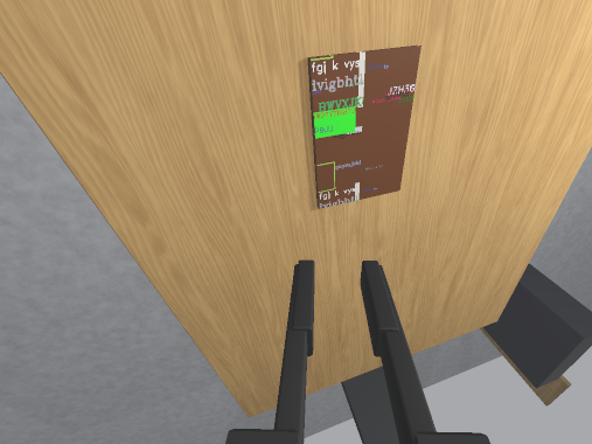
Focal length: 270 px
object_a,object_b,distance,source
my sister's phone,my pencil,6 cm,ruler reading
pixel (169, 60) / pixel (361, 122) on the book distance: 25 cm
